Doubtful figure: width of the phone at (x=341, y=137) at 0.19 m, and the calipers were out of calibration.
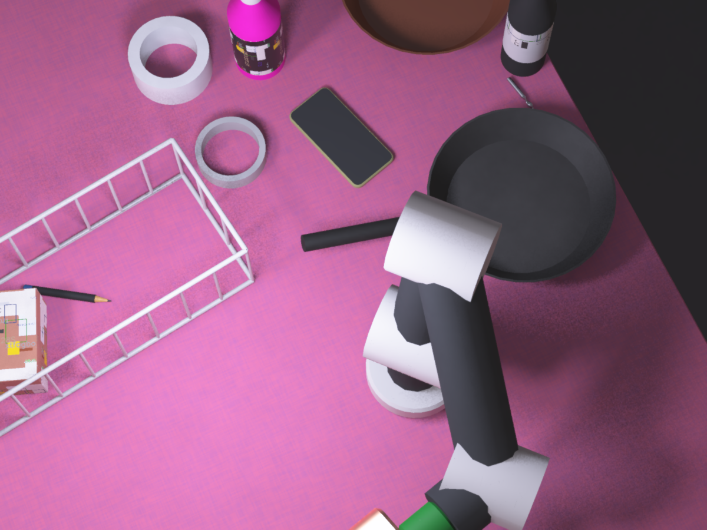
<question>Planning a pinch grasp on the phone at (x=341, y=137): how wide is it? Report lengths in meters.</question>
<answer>0.07</answer>
